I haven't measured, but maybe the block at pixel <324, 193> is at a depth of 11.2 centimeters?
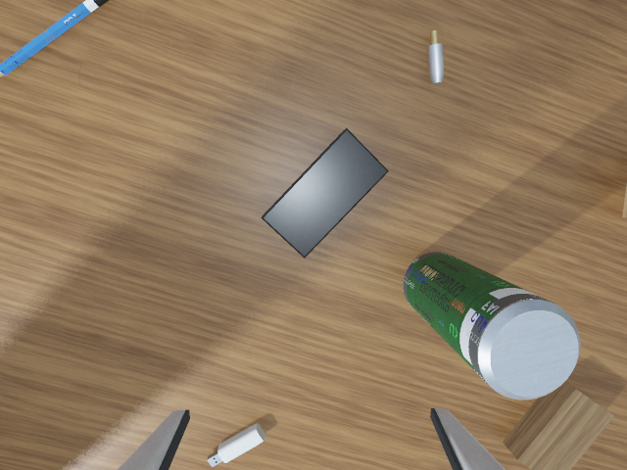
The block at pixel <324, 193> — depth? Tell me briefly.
27.7 centimeters.
